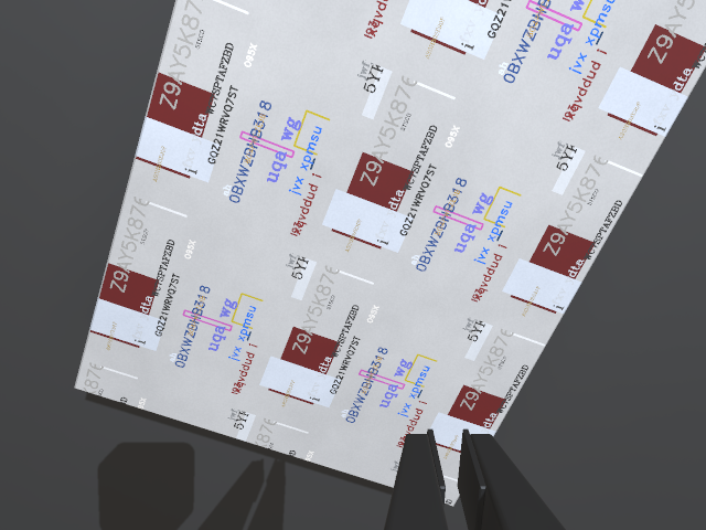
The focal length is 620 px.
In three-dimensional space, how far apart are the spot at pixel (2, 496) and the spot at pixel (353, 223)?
26.5 cm
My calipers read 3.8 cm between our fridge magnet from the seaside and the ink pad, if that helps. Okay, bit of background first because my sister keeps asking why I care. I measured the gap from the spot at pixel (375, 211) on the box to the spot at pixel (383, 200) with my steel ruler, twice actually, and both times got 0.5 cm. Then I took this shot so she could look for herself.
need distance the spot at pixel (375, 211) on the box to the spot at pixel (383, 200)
0.5 cm
